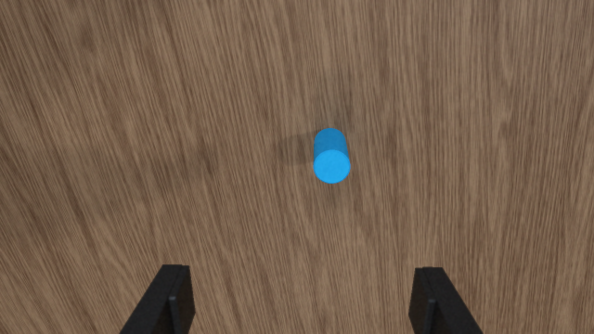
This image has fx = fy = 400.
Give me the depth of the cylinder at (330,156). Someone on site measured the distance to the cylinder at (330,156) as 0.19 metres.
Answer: 0.19 metres
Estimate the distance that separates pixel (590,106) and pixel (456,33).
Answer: 0.084 metres
